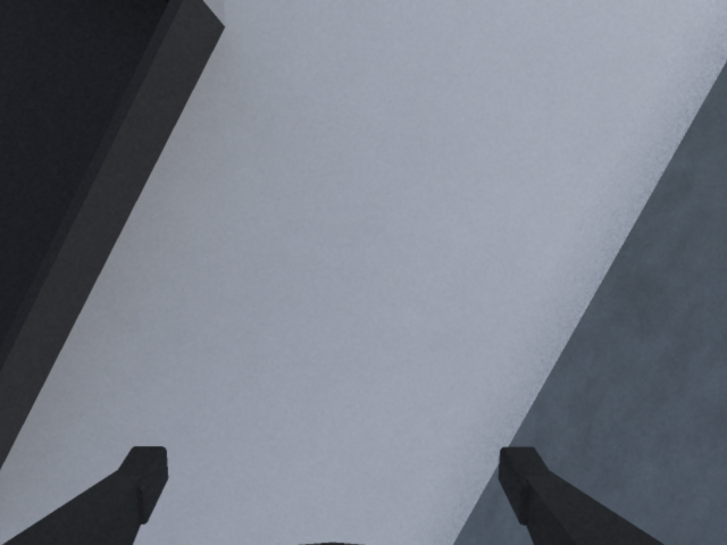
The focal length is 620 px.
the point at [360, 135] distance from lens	22.3 centimeters
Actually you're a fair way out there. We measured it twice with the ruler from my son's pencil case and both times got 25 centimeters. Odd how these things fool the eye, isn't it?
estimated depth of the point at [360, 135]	25 centimeters
